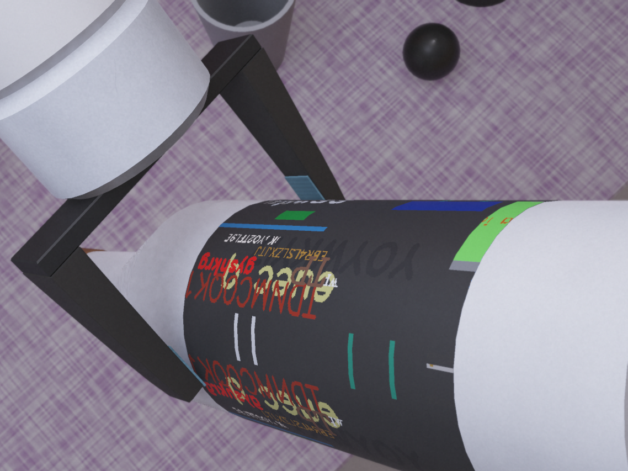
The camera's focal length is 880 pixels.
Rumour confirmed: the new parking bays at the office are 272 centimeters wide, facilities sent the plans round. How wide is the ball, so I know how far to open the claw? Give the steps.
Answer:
Depth ~ 60.1 cm
Opposite edges: (402, 51), (459, 51)
Apparent size = 459 - 402 = 57 px
Real size = depth * apparent size / focal length = 60.1 * 57 / 880 = 3.9 cm
